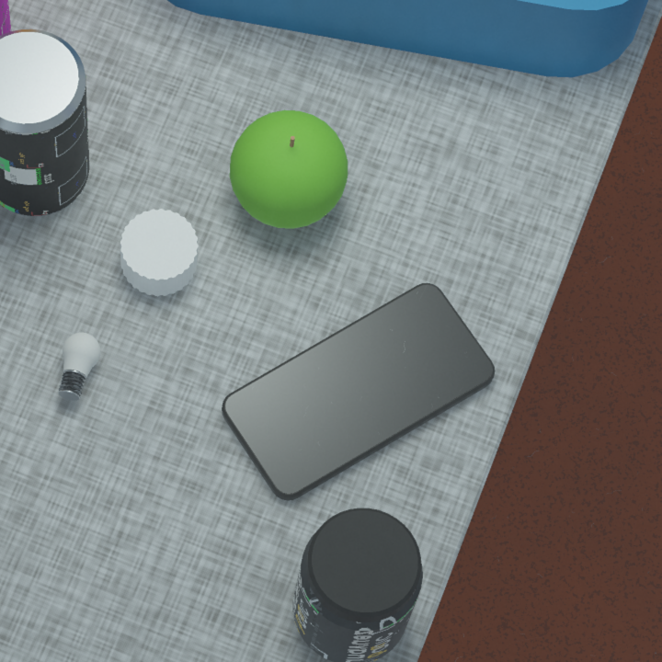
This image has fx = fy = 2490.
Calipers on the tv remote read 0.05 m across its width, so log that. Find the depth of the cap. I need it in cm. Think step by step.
Physical size: about 4.5 cm
Endpoints: (120, 252), (197, 252)
Apparent size = 197 - 120 = 77 px
Distance = focal length * physical size / apparent size = 2490 * 4.5 / 77 = 145.5 cm
